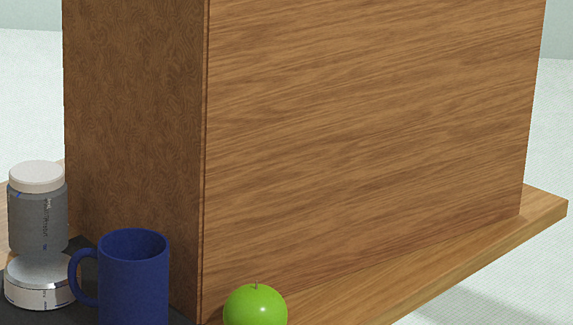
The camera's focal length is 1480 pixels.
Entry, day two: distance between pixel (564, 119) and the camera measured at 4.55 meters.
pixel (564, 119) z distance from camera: 4.55 meters
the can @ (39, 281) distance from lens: 1.92 meters
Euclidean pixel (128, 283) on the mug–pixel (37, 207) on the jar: 0.25 meters
